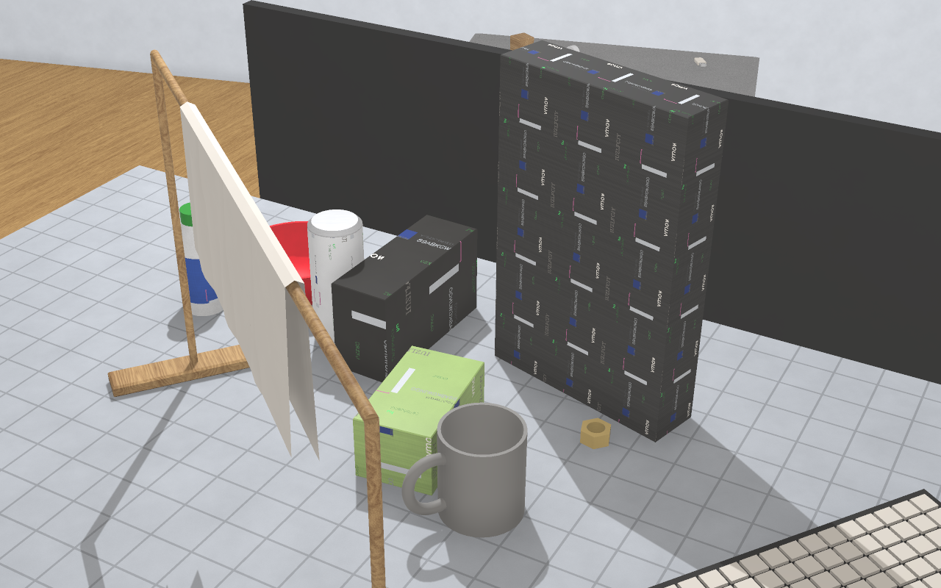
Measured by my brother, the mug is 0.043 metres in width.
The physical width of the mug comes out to 0.043 metres.
